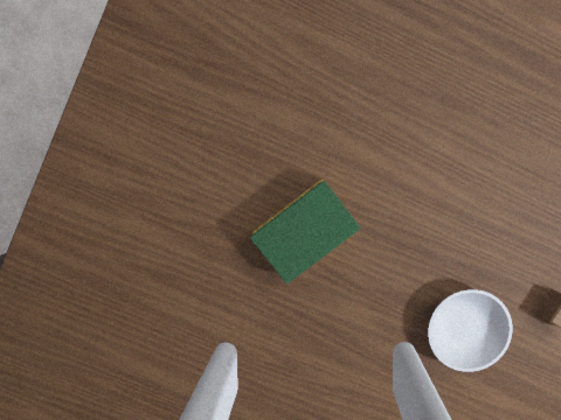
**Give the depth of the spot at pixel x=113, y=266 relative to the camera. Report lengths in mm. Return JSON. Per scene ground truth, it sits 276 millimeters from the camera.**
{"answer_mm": 276}

